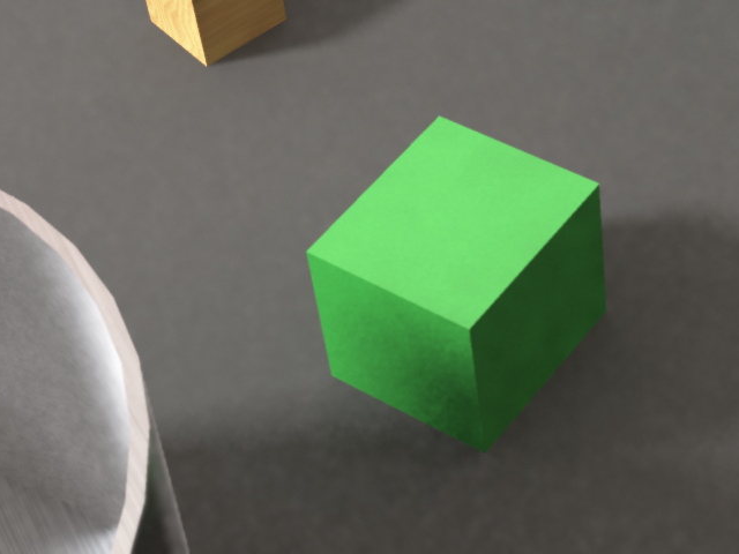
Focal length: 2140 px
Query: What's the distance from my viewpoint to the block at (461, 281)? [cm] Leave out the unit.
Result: 42.6
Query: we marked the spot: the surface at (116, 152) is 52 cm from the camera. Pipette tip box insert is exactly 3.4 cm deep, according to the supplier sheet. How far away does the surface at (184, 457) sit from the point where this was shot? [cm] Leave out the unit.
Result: 45.3
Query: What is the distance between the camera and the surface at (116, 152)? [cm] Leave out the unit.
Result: 52
